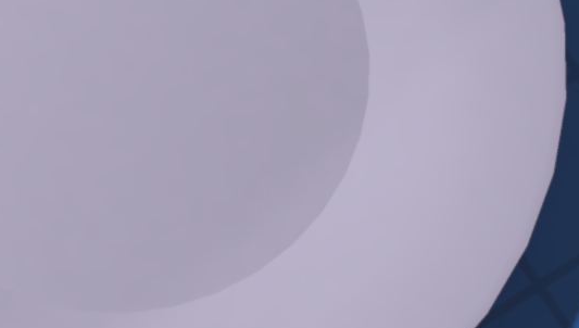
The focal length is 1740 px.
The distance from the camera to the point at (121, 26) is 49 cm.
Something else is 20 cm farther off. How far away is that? 69 cm
